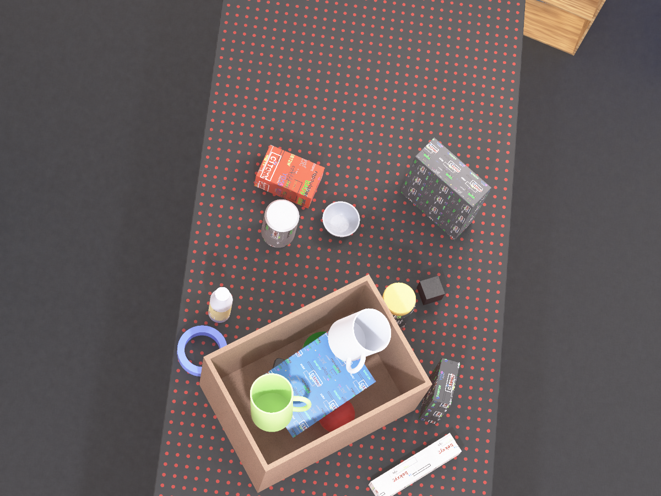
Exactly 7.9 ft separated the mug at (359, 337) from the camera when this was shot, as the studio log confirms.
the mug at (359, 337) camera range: 7.9 ft
